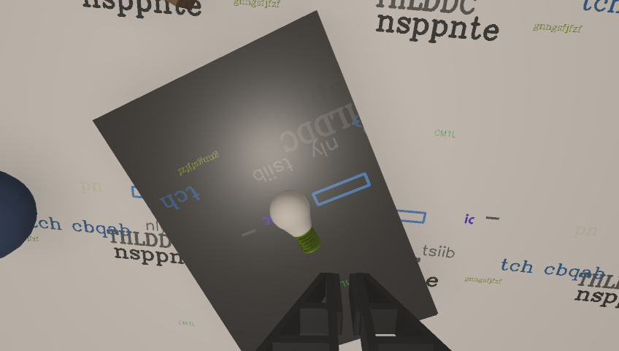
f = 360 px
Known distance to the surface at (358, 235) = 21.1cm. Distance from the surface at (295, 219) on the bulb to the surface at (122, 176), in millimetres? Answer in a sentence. I get 124 mm.
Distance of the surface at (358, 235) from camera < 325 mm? yes
